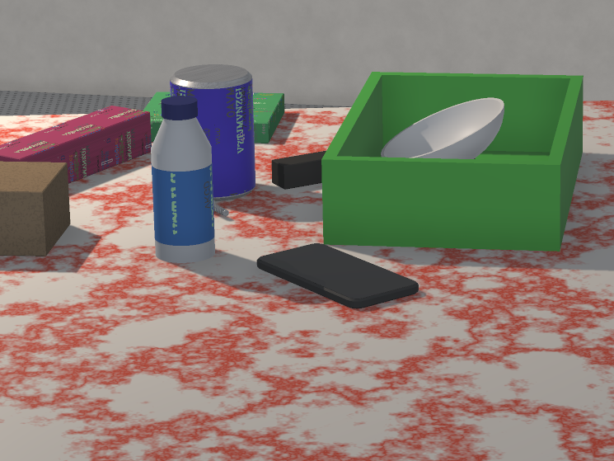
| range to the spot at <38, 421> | 1.8 m. |
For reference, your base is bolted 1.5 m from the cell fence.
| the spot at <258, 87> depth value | 5.7 m. |
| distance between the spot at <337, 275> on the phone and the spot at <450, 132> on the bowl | 0.3 m. |
